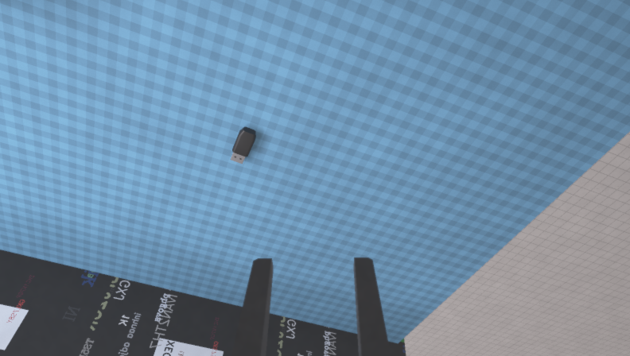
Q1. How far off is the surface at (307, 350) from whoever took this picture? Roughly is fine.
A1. 59 centimetres, roughly.

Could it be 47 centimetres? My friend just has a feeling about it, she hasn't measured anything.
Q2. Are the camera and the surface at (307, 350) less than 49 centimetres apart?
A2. no

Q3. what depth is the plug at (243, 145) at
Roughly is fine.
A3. The camera is 39 centimetres from the plug at (243, 145).

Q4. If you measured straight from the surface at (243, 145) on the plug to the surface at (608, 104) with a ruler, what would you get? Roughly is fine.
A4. 31 centimetres or so.

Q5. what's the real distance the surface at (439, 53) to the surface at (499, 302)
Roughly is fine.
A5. Straight line: 203 centimetres.

